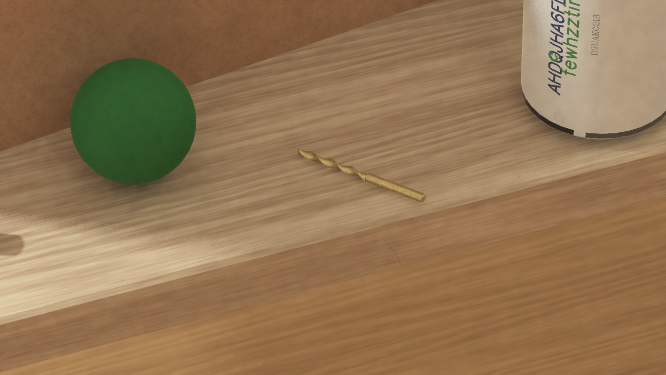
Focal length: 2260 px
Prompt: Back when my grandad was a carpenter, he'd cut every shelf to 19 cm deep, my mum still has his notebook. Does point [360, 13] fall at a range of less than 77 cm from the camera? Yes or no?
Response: No.

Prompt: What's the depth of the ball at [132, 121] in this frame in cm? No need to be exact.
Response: The ball at [132, 121] sits 88 cm from the camera.

